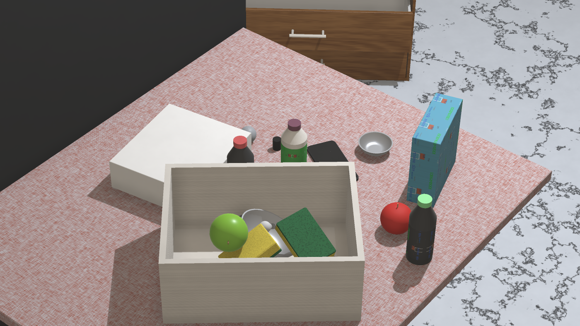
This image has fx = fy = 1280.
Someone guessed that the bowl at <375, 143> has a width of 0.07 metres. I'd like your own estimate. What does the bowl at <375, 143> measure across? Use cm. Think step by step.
Depth ≈ 301.2 cm
Endpoints: (358, 143), (392, 143)
Span in pixels = 392 − 358 = 34 px
Actual span = depth × span in pixels ÷ focal length = 301.2 × 34 ÷ 1280 = 8.0 cm
